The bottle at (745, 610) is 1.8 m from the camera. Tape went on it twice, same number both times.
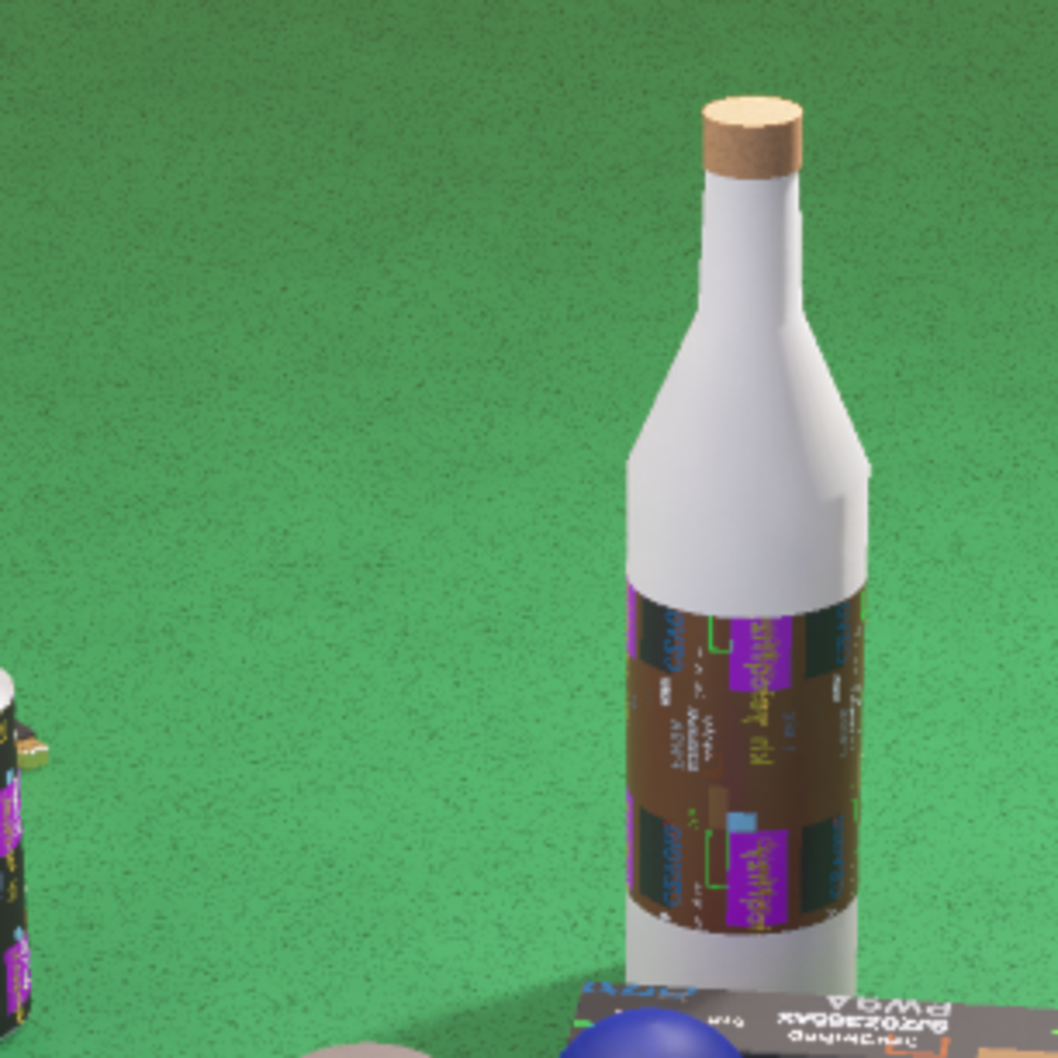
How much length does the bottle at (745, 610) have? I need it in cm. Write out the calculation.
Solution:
Distance from the camera ≈ 180.0 cm (from the question)
Endpoints: (746, 98), (746, 990)
Apparent size = 990 - 98 = 892 px
Focal length ≈ 4730 px
Real size = distance from the camera * apparent size / focal length = 180.0 * 892 / 4730 = 33.9 cm
